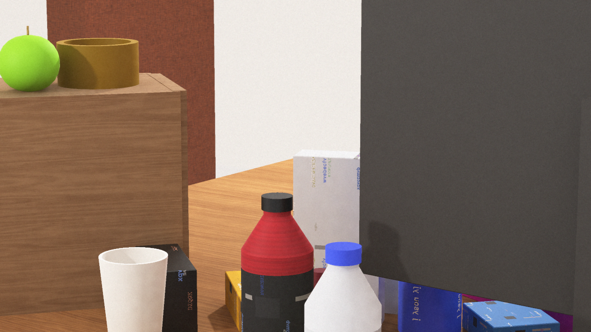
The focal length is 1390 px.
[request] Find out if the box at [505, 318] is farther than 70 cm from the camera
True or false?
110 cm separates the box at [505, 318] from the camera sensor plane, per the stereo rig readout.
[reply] True
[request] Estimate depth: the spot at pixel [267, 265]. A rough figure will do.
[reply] 100 cm
